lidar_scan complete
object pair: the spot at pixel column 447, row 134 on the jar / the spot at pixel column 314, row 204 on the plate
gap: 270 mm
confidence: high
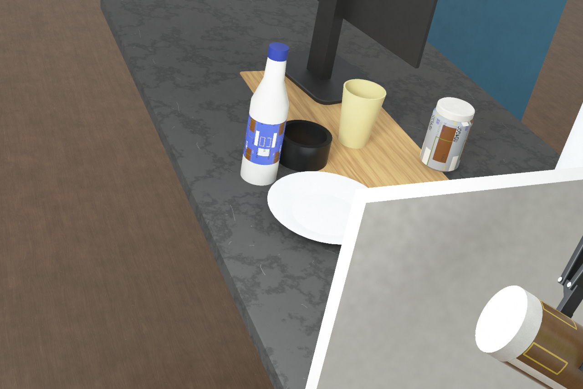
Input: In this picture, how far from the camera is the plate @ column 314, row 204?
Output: The depth is 1140 mm.
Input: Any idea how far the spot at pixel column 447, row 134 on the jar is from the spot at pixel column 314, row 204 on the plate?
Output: Straight line: 270 mm.
